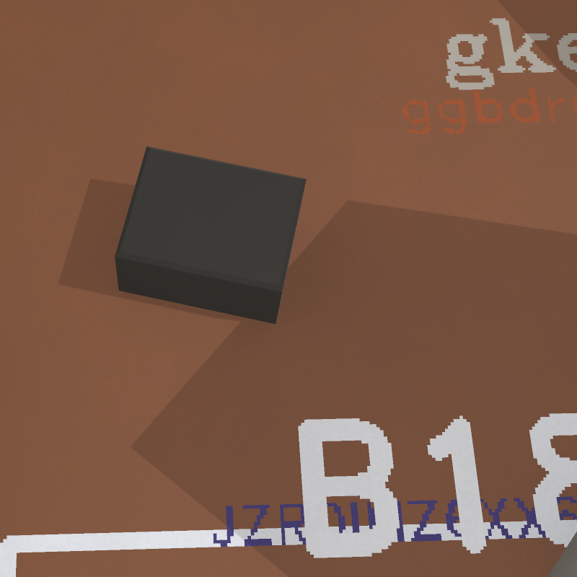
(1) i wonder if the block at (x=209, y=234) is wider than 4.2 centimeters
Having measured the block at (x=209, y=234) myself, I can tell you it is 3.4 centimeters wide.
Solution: No.
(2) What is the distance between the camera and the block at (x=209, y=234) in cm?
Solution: 22.5
